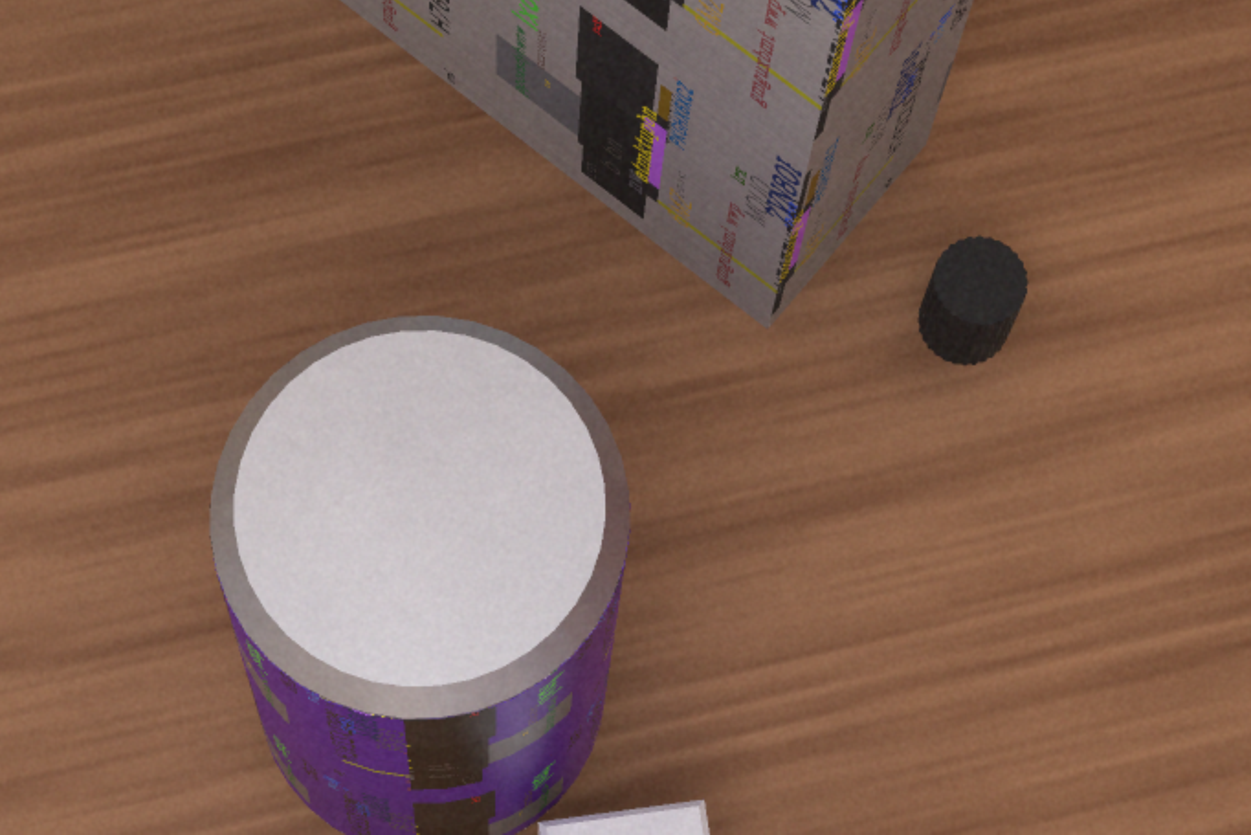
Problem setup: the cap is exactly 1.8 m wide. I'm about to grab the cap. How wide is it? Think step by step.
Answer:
1.8 m can't be right, so I'll go by the picture.
Depth ≈ 61.1 cm
Endpoints: (928, 283), (1015, 317)
Size in the image = √((1015 - 928)² + (317 - 283)²) = 93 px
Focal length ≈ 3130 px
Actual size = depth × size in the image / focal length = 61.1 × 93 / 3130 = 1.8 cm
